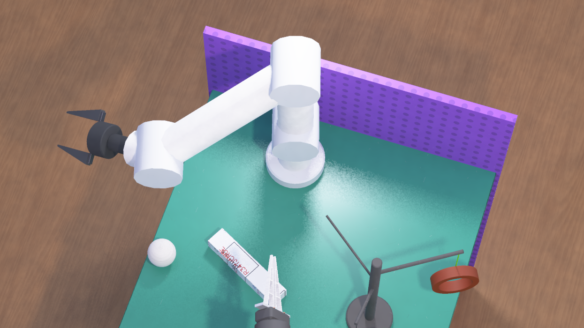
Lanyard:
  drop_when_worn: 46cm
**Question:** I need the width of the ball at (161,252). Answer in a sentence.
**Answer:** The physical width of the ball at (161,252) comes out to 6cm.

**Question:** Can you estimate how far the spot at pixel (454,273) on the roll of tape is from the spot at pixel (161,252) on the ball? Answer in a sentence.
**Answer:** The Euclidean distance from the spot at pixel (161,252) on the ball to the spot at pixel (454,273) on the roll of tape measures 70cm.

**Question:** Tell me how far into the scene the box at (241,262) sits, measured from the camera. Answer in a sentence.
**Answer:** The camera sees the box at (241,262) at a depth of 375cm.

